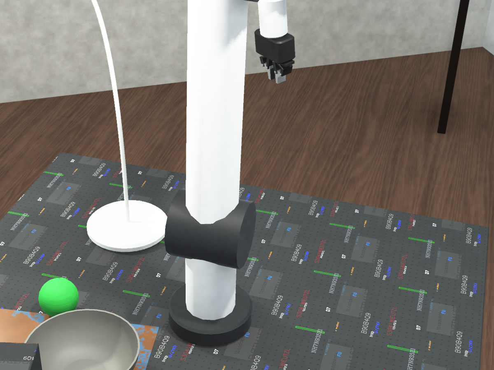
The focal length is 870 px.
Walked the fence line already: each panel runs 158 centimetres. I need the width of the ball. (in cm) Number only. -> 7
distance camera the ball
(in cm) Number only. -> 144
